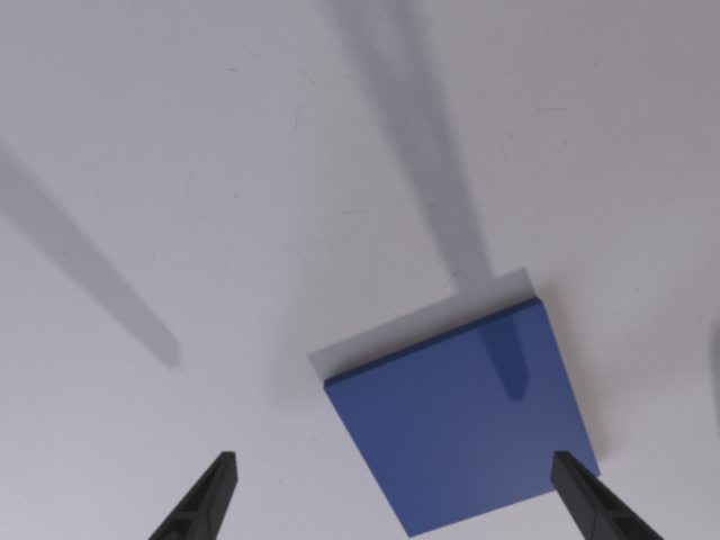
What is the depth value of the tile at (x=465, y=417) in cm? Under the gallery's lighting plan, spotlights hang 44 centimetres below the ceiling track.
13.2 centimetres
